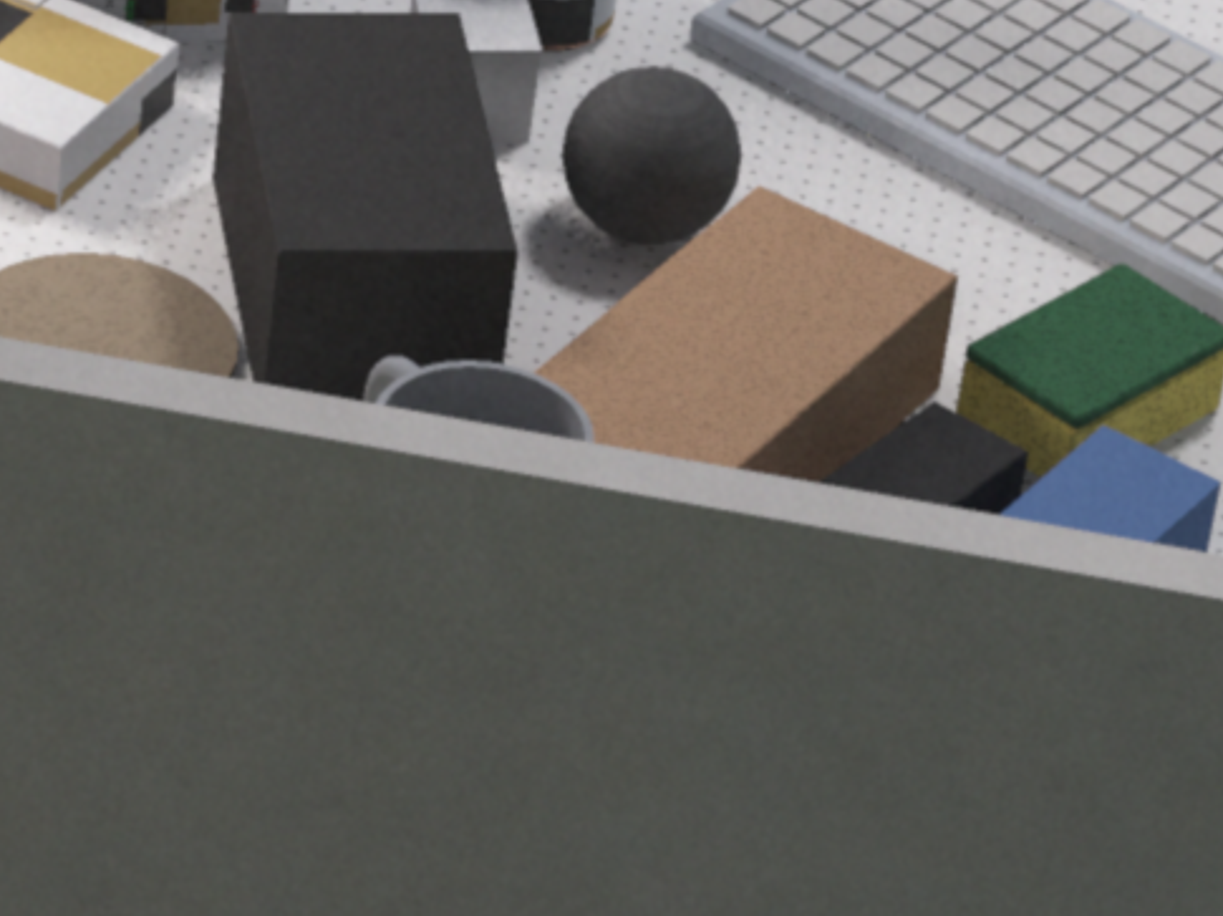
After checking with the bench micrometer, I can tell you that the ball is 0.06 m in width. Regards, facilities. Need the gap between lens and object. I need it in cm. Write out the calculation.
Actual span = 6.0 cm (as stated)
Edge pixels: (563, 155), (740, 155)
Apparent span = 740 - 563 = 177 px
Focal length ≈ 8280 px
Distance from the camera = focal length * actual span / apparent span = 8280 * 6.0 / 177 = 280.7 cm
